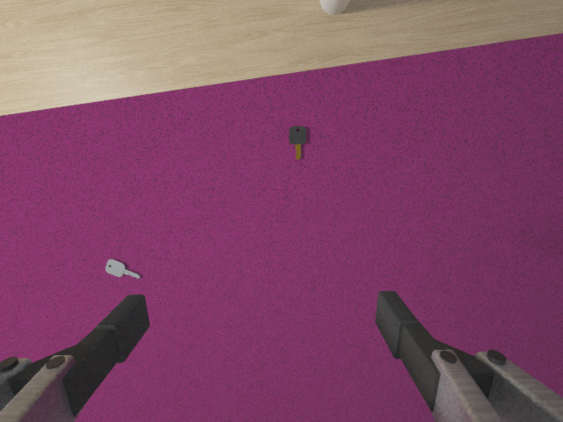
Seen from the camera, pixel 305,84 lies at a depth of 11 inches.
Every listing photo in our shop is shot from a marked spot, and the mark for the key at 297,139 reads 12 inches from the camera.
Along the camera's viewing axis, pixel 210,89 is 11 inches out.
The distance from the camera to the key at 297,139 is 12 inches.
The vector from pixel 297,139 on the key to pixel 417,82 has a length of 6 inches.
